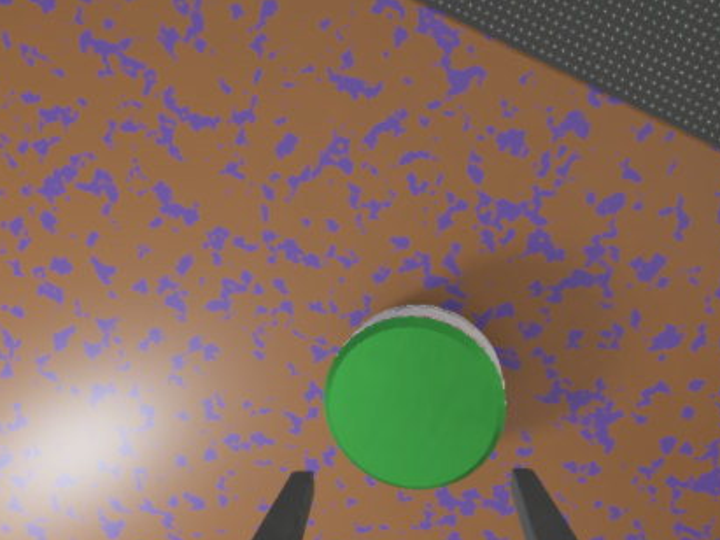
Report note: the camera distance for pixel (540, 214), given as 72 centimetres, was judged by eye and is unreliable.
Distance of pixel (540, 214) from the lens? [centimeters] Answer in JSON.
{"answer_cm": 23.7}
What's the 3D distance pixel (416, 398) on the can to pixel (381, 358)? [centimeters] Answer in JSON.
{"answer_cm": 2.4}
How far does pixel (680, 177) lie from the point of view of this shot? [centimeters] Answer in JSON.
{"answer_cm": 22.2}
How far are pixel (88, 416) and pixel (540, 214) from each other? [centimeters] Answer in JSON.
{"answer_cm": 27.6}
